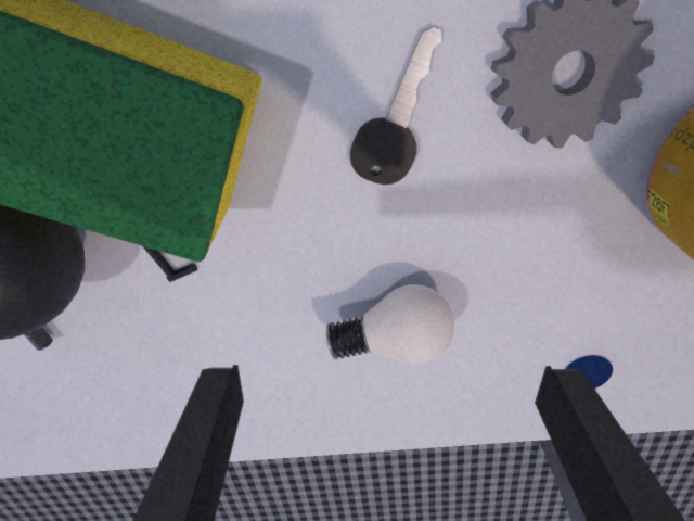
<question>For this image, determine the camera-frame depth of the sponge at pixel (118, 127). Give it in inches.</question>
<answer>5.1 in.</answer>
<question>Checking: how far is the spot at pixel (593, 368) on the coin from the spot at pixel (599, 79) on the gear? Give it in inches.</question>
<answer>5.8 in.</answer>
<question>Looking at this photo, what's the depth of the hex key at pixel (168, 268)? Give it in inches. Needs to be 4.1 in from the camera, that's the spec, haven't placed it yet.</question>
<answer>7.9 in.</answer>
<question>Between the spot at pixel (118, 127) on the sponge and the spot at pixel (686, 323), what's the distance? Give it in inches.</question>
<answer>10 in.</answer>
